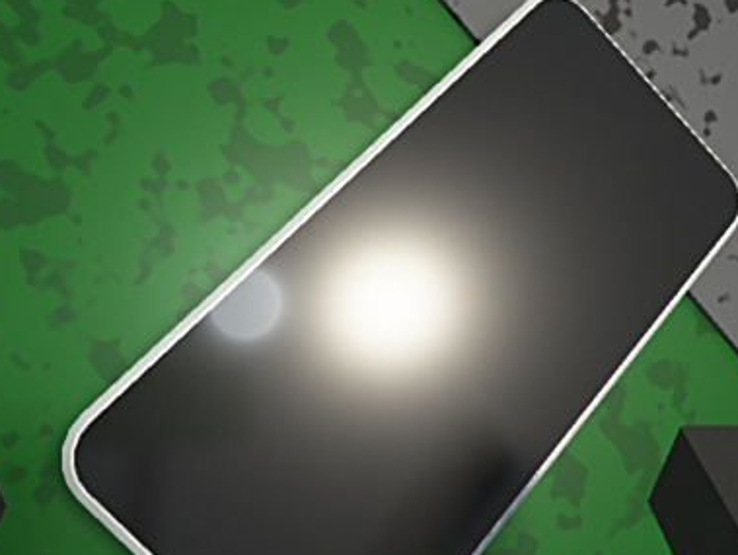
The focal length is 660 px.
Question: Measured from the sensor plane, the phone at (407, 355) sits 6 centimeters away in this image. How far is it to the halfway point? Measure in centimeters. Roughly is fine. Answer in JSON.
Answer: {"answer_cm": 3}

